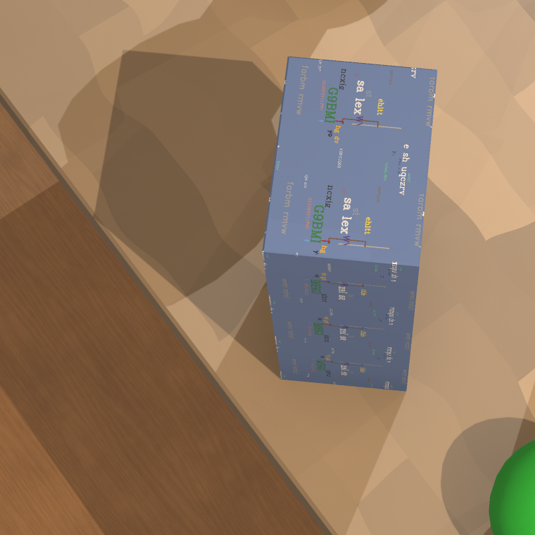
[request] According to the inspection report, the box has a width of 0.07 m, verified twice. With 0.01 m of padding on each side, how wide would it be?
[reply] 0.09 m
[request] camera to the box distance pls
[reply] 0.7 m
